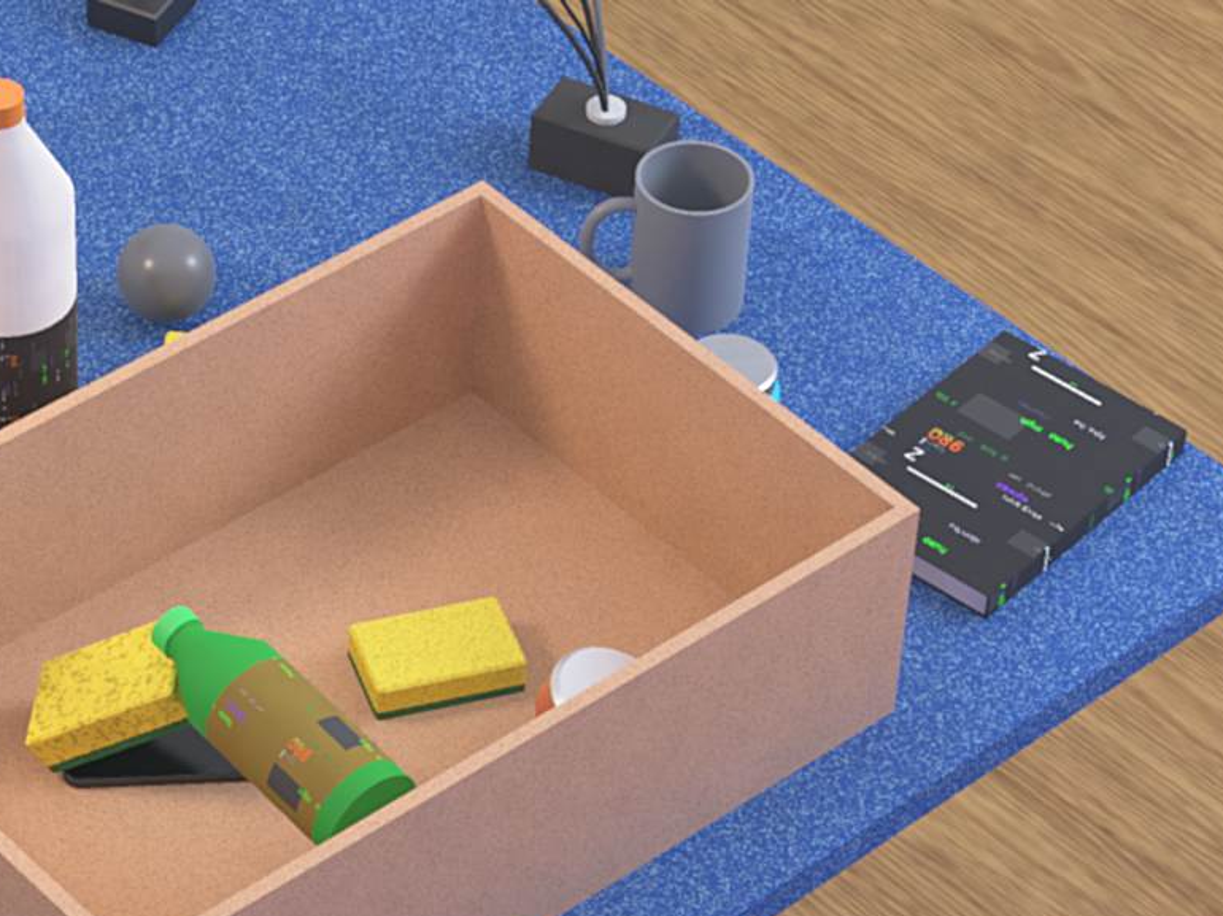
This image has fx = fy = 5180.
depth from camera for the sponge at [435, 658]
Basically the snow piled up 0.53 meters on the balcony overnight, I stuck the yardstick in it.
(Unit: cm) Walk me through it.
Actual size ≈ 10.3 cm
Edge pixels: (357, 674), (517, 642)
Size in the image = √((517 − 357)² + (674 − 642)²) = 163 px
Depth = focal length × actual size / size in the image = 5180 × 10.3 / 163 = 327.3 cm
